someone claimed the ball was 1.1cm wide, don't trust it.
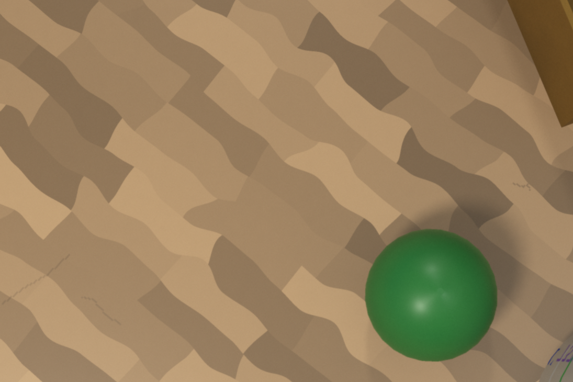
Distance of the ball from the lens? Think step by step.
True size ≈ 3.9 cm
Endpoints: (372, 264), (489, 326)
Size in pixels = √((489 − 372)² + (326 − 264)²) = 132 px
Focal length ≈ 990 px
Distance from the camera = focal length × true size ÷ size in pixels = 990 × 3.9 ÷ 132 = 29.2 cm
